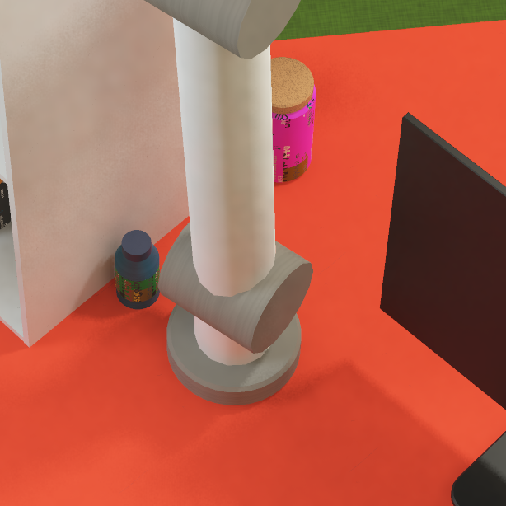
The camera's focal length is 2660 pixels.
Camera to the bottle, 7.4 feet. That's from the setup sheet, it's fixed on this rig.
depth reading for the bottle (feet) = 7.4
